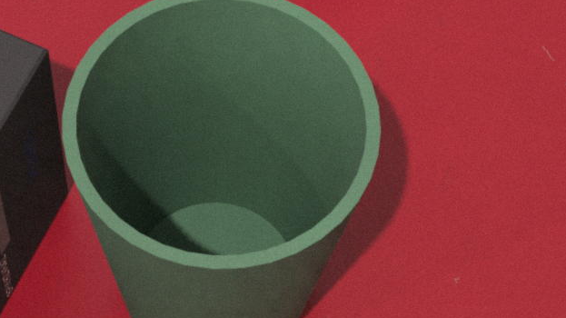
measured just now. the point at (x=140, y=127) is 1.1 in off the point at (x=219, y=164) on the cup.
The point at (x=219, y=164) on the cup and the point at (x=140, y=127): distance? Straight line: 1.1 in.
